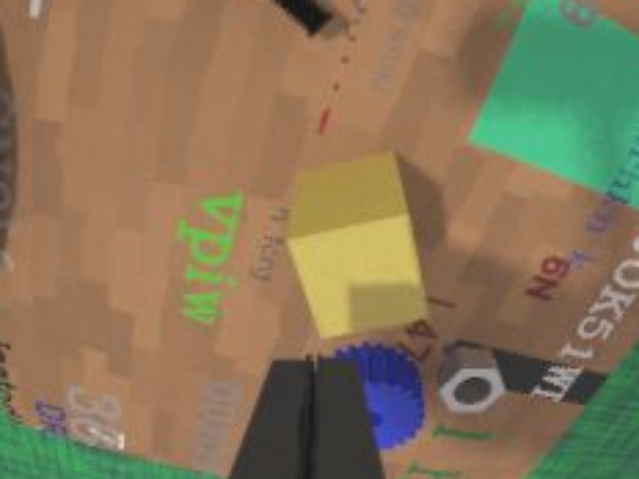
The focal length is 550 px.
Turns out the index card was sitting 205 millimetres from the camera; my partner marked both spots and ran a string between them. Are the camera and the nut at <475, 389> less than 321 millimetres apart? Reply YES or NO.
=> YES.
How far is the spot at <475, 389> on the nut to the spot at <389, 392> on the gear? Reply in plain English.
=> Straight-line distance, the spot at <475, 389> on the nut to the spot at <389, 392> on the gear: 47 millimetres.
